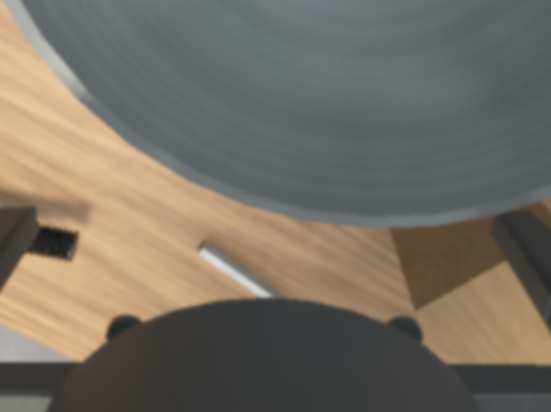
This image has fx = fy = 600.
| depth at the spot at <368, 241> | 20.3 cm |
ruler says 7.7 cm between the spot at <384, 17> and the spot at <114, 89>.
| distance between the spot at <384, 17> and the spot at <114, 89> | 7.7 cm |
